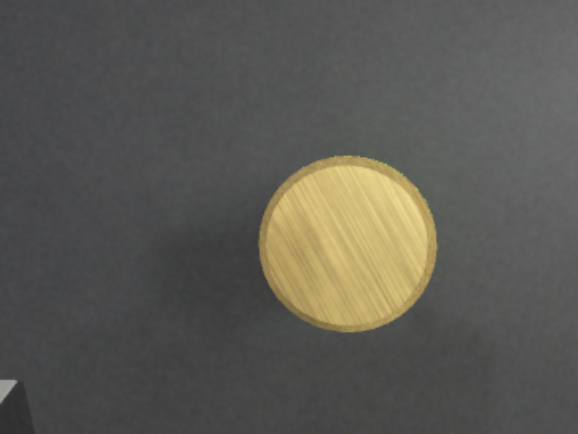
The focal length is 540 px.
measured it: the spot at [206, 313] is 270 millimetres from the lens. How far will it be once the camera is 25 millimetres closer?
245 millimetres
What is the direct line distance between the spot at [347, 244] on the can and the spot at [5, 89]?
about 210 millimetres
